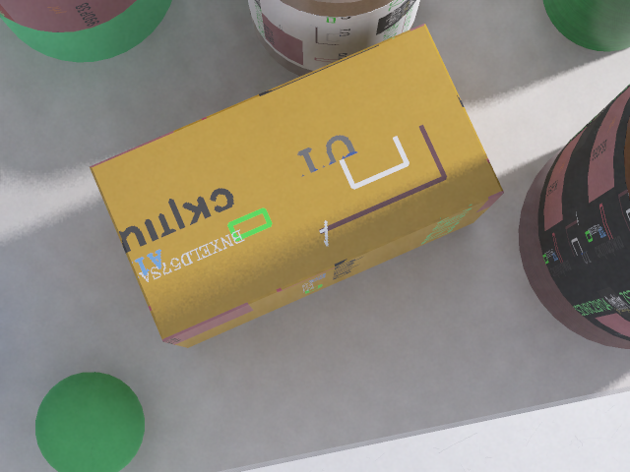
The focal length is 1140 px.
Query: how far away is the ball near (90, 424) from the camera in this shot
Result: approximately 40.1 centimeters
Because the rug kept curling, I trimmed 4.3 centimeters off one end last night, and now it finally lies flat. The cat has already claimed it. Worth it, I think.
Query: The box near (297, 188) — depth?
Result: approximately 37.6 centimeters
